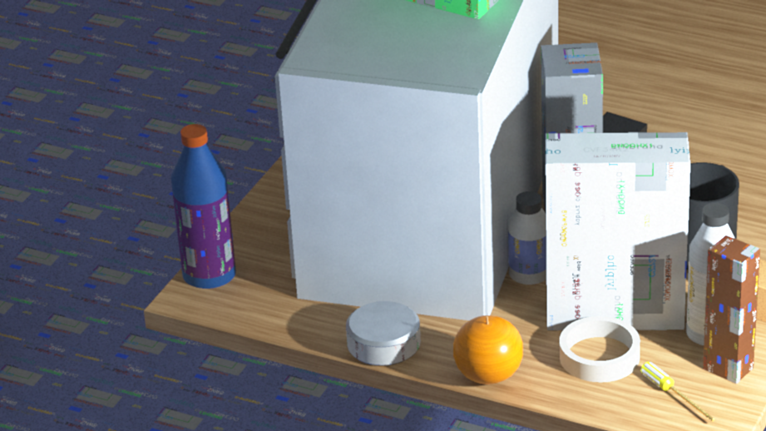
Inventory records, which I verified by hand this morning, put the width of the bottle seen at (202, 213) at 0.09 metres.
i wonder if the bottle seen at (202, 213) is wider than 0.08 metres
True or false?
True.
